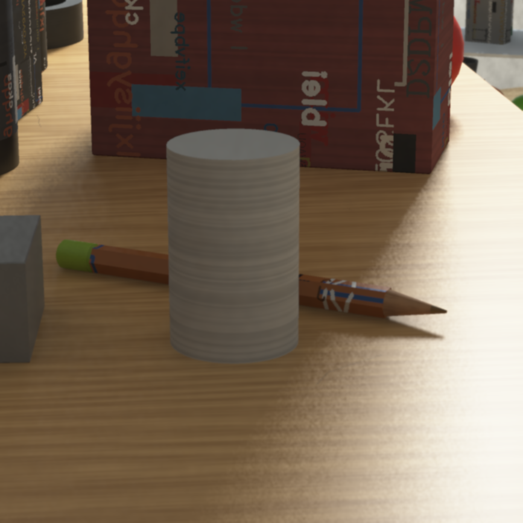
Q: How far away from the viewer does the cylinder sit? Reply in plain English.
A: 44.8 centimeters or so.
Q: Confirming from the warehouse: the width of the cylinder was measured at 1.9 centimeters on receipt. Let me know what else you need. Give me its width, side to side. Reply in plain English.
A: 1.9 centimeters wide.
